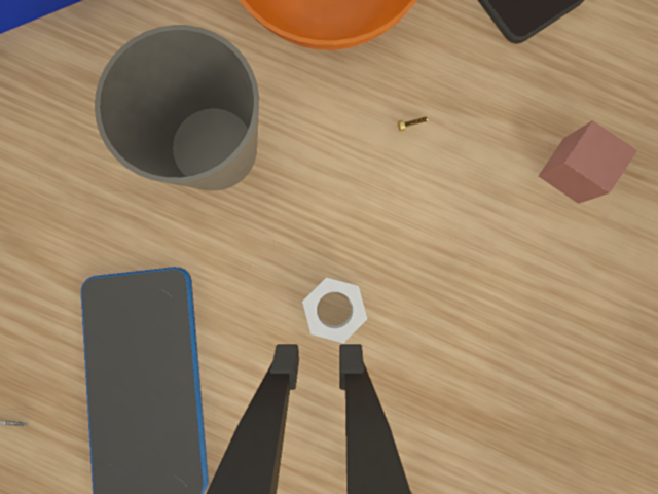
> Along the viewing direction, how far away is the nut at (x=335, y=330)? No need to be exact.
28cm
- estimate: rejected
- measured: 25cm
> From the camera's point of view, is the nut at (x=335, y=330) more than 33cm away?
Nope
